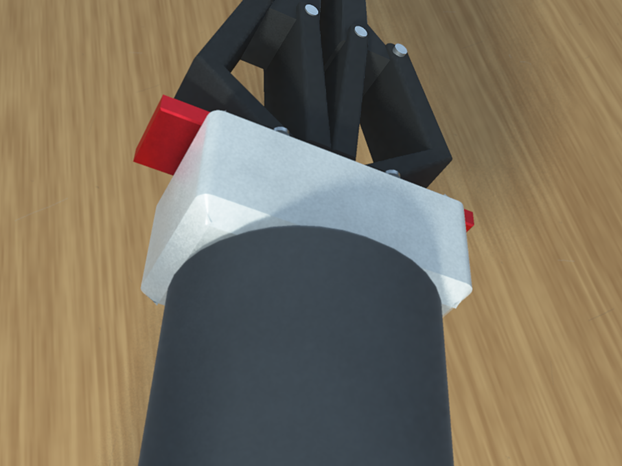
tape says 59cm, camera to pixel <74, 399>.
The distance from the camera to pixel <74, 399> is 59cm.
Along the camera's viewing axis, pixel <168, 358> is 21cm out.
